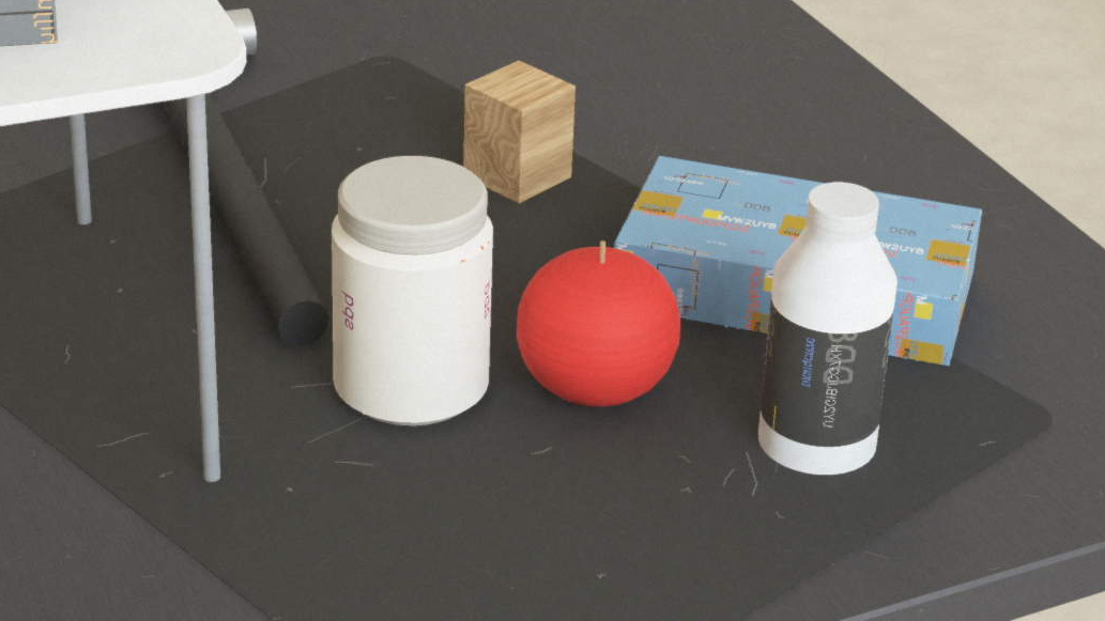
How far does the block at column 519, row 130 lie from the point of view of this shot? 50 inches
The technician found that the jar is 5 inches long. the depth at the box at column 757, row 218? 50 inches
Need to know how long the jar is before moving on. 5 inches
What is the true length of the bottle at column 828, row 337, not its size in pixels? 6 inches
